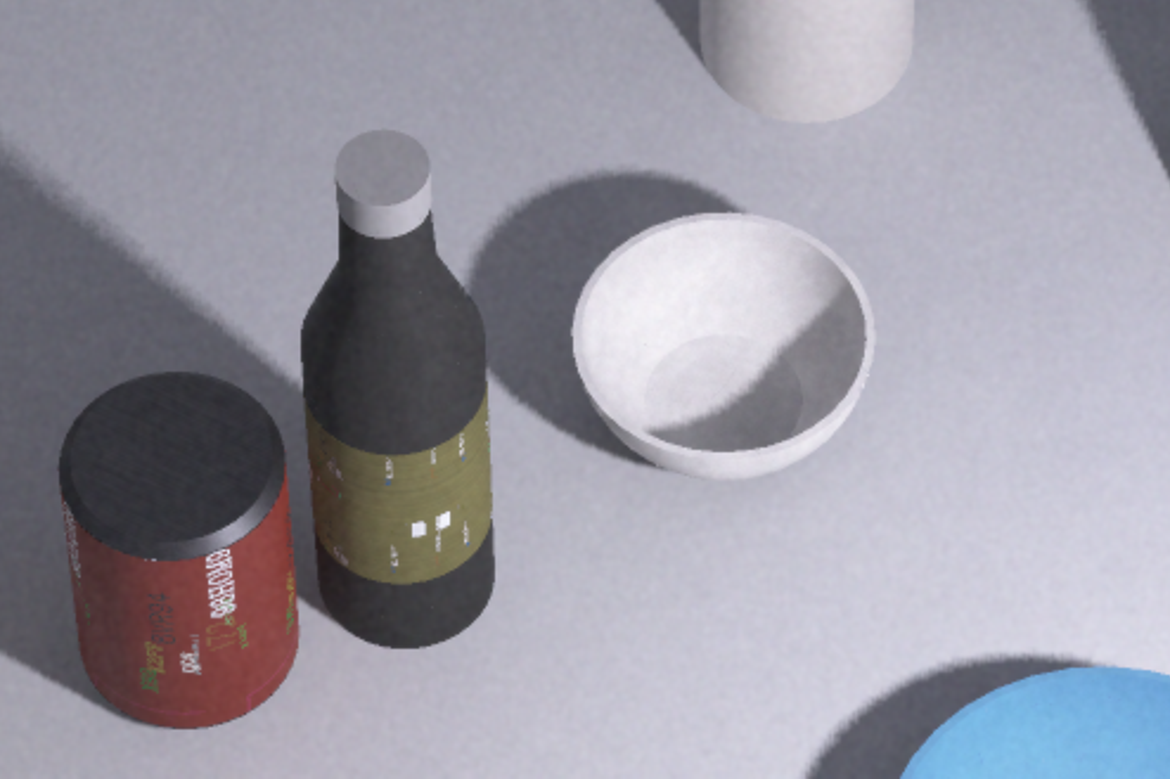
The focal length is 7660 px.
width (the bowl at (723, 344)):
0.1 m
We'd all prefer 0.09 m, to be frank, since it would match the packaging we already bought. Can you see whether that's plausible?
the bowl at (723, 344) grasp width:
0.1 m
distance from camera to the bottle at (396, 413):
2.46 m
